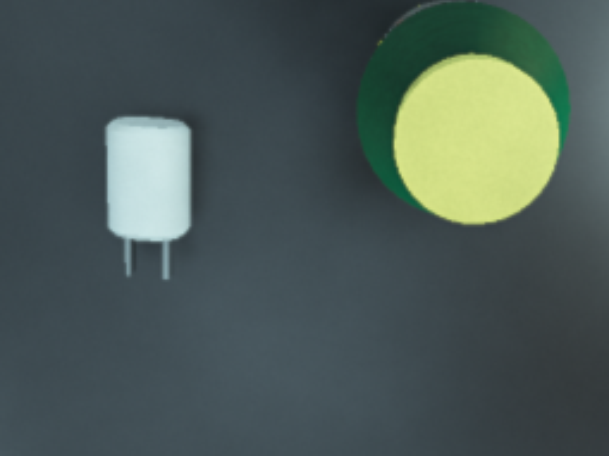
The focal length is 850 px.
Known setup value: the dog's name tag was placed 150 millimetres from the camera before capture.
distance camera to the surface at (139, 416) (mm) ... 327
